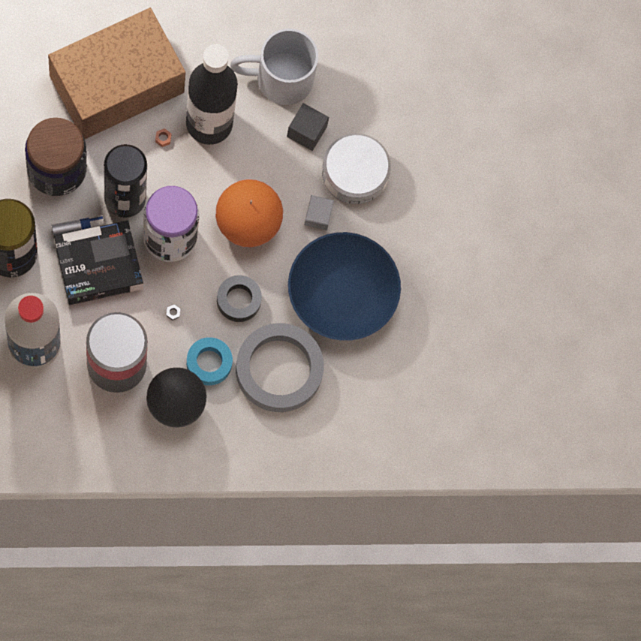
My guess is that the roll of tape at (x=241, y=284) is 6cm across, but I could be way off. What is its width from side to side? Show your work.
Depth ≈ 344.5 cm
Edges: (217, 298), (261, 298)
Apparent span = 261 - 217 = 44 px
Focal length ≈ 2780 px
Real span = depth · apparent span / focal length = 344.5 · 44 / 2780 = 5.5 cm
